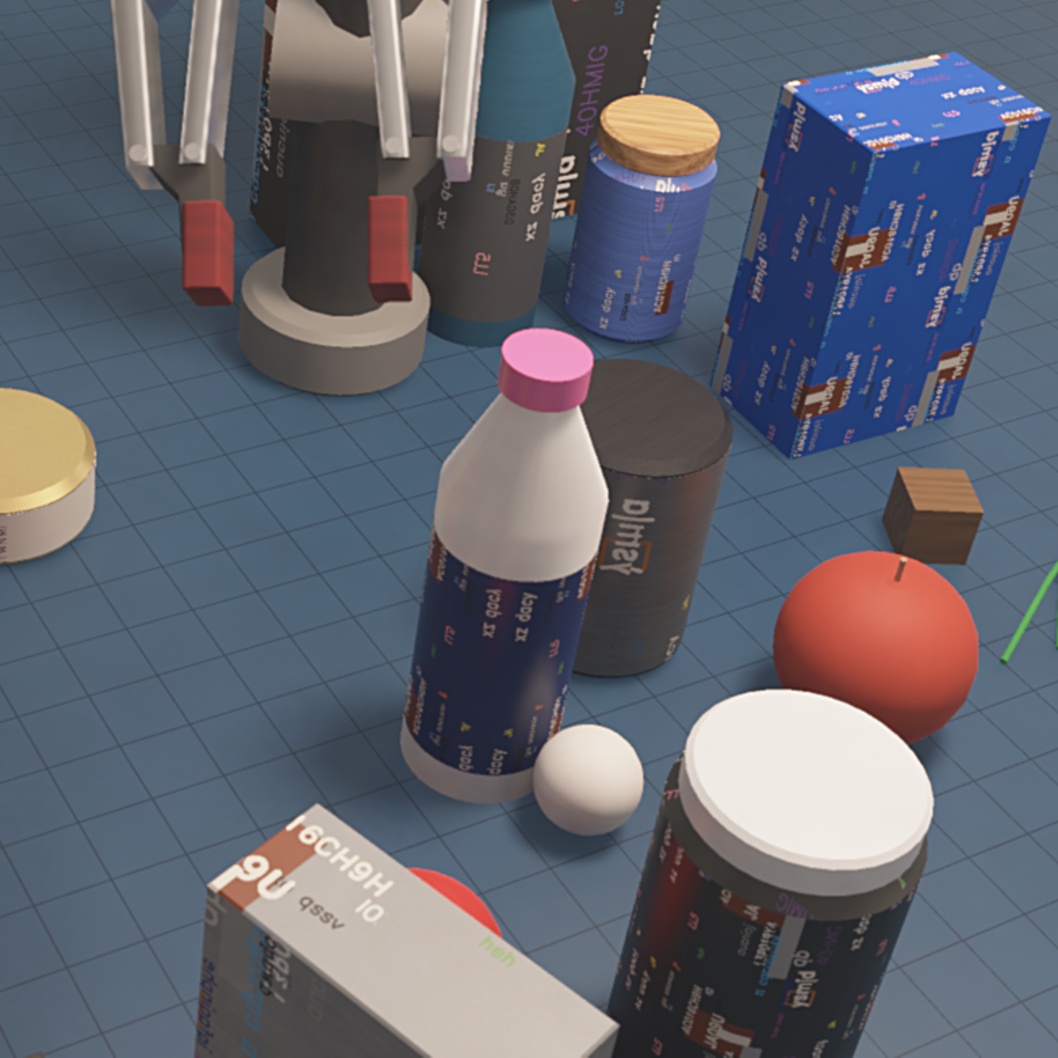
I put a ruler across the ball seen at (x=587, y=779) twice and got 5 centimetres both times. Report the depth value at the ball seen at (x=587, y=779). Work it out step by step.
True size ≈ 5.0 cm (as stated)
Endpoints: (533, 780), (641, 780)
Size in pixels = 641 − 533 = 108 px
Focal length ≈ 2120 px
Distance = focal length × true size / size in pixels = 2120 × 5.0 / 108 = 98.1 cm
